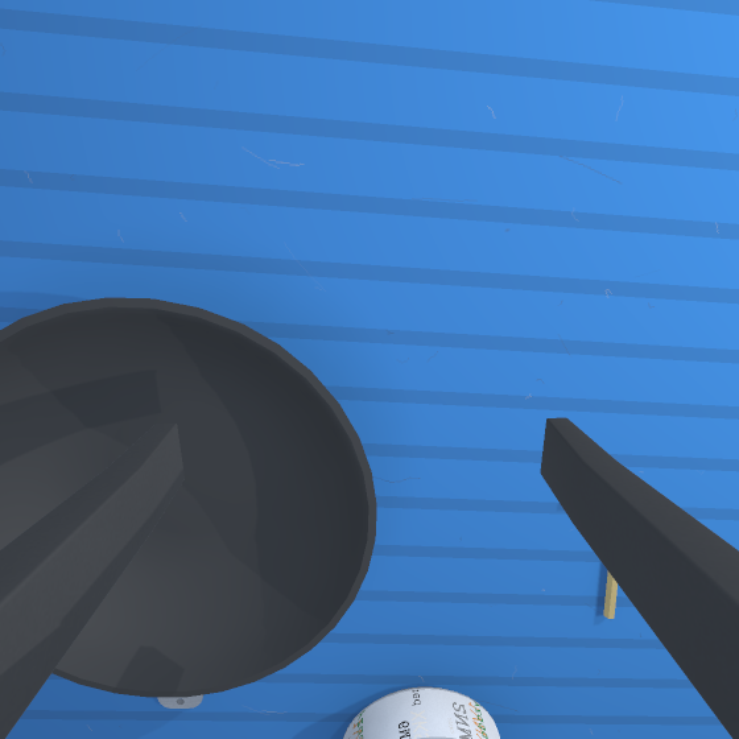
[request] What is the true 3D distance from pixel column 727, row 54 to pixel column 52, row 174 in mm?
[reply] approx. 253 millimeters
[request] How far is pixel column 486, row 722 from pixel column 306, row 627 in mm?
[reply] approx. 122 millimeters
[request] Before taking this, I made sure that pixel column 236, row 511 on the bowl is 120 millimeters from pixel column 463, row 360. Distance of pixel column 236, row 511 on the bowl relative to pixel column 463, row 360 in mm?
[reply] 120 millimeters
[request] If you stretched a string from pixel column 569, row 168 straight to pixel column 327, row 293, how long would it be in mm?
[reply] approx. 105 millimeters
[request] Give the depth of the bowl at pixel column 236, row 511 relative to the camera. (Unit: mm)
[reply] approx. 228 millimeters
